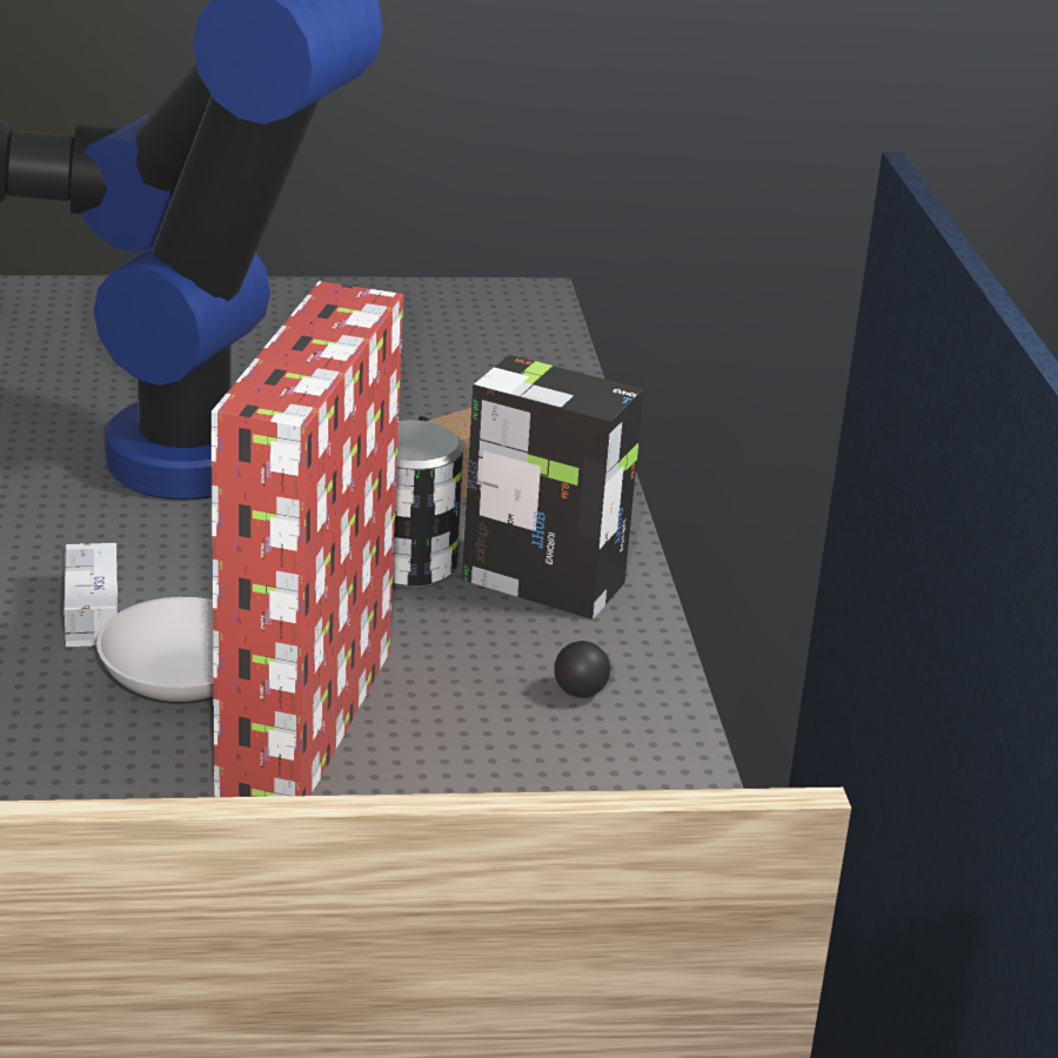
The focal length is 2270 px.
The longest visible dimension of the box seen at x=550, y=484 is 18 centimetres.
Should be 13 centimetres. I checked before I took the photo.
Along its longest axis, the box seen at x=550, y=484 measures 13 centimetres.
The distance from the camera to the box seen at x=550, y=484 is 122 centimetres.
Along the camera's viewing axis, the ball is 116 centimetres out.
